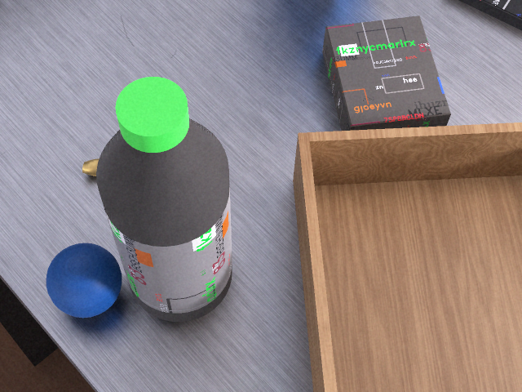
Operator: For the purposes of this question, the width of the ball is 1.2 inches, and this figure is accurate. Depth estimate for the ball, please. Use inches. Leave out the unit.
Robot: 13.2
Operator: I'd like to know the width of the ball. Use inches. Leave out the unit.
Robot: 1.2
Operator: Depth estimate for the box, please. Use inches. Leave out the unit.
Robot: 15.7
